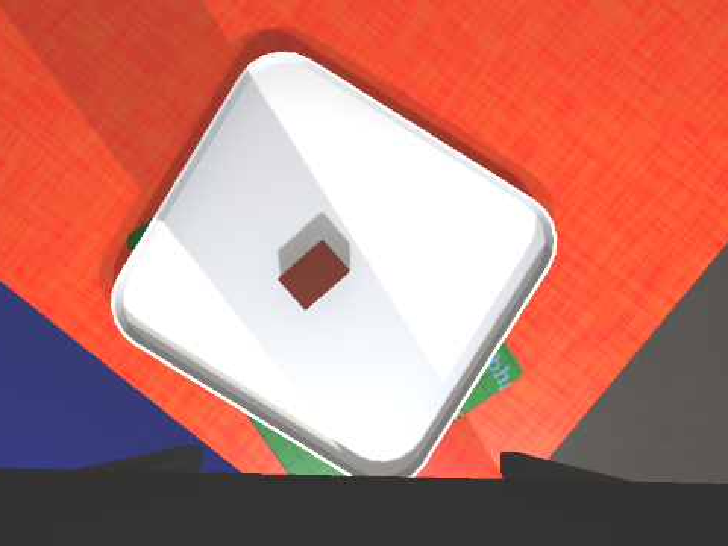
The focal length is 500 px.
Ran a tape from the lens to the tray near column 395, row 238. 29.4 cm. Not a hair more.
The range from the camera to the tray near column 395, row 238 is 29.4 cm.
